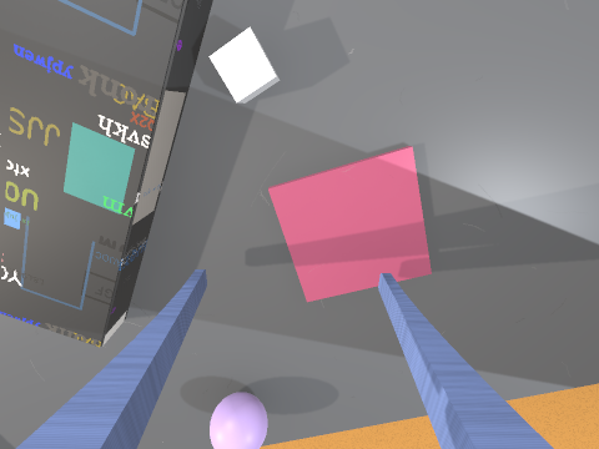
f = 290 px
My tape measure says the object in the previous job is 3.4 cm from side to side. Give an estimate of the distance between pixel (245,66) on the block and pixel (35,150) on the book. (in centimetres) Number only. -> 10.1
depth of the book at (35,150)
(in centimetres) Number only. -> 12.5
